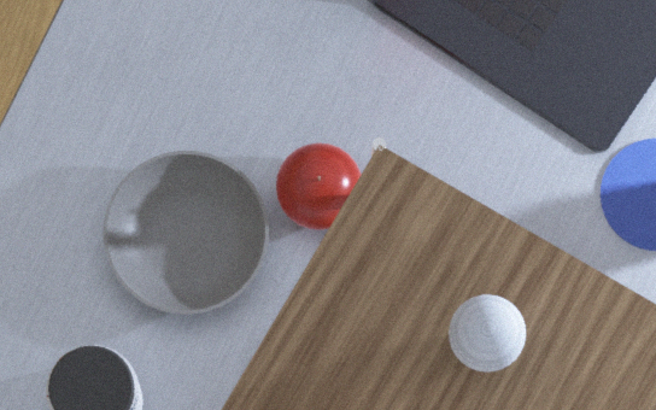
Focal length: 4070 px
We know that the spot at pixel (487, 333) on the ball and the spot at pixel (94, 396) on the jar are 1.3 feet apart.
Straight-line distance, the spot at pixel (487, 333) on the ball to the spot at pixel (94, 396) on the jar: 1.3 feet.
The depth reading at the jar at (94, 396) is 10.7 feet.
